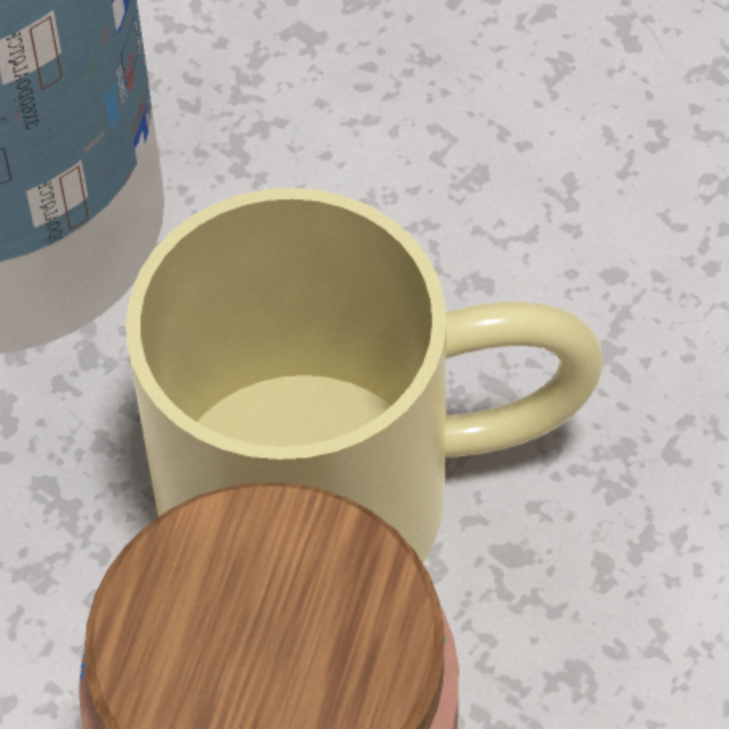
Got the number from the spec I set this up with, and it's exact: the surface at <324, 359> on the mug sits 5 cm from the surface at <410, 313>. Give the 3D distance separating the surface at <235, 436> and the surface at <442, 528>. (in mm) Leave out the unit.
55
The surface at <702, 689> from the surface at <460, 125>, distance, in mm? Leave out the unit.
168
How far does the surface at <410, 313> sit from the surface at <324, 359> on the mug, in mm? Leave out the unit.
50
